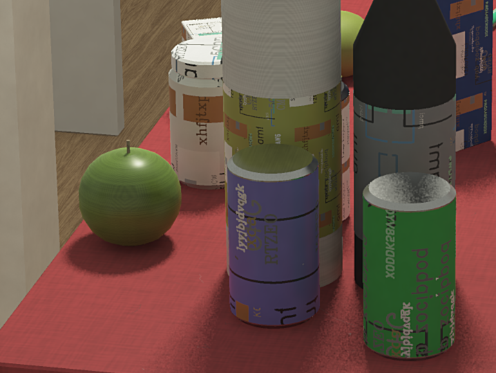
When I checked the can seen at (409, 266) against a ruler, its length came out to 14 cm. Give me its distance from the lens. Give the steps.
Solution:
Real span ~ 14.0 cm, as given
Endpoints: (409, 172), (409, 360)
Apparent span = 360 - 172 = 188 px
Focal length ~ 3180 px
Distance = focal length * real span / apparent span = 3180 * 14.0 / 188 = 236.8 cm
